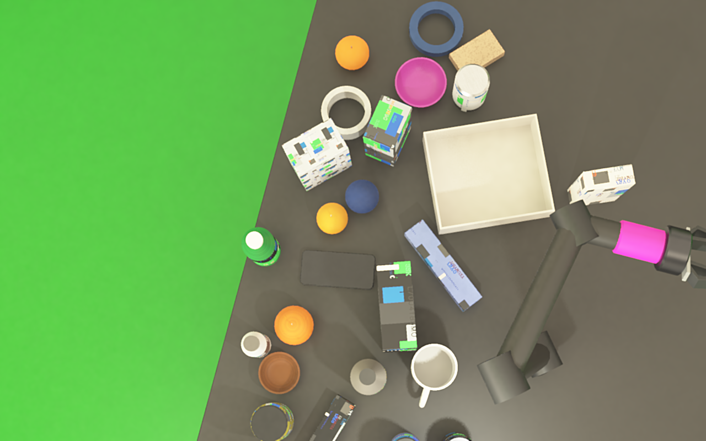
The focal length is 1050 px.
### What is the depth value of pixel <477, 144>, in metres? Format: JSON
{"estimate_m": 2.1}

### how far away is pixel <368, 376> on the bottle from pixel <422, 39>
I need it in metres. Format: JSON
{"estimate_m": 0.7}

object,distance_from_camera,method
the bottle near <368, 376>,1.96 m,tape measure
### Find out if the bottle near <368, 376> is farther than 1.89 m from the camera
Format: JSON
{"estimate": true}

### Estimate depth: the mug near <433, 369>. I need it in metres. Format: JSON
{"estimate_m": 2.13}

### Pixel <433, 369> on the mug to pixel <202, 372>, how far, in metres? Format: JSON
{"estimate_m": 1.05}

